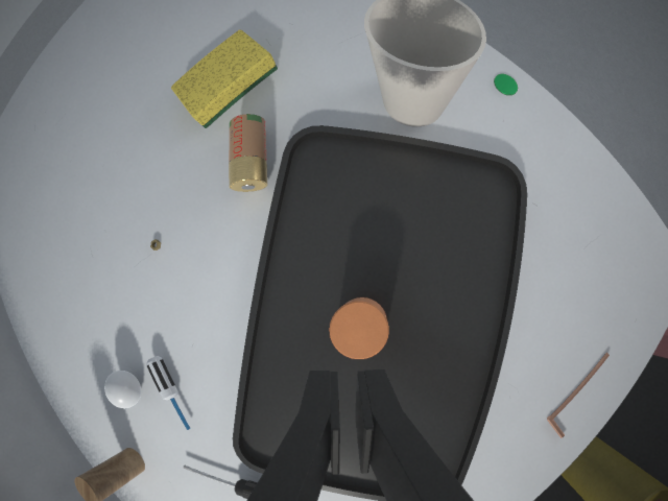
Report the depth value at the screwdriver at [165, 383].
10.1 inches
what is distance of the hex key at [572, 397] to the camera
8.5 inches
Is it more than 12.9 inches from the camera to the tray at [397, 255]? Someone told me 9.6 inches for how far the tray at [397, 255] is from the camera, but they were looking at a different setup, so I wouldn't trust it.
No
